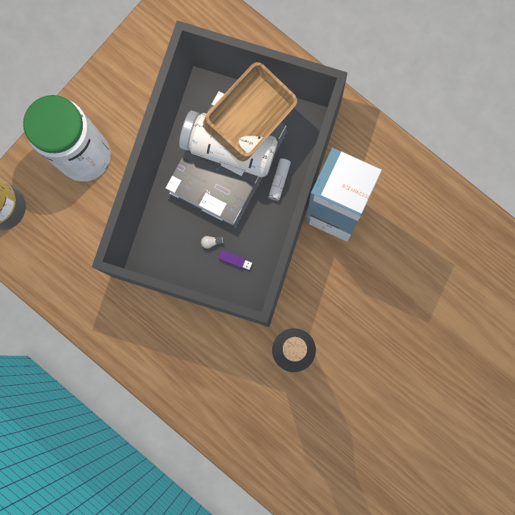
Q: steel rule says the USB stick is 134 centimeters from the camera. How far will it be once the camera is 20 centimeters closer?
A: 114 centimeters
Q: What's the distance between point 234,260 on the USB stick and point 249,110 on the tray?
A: 29 centimeters
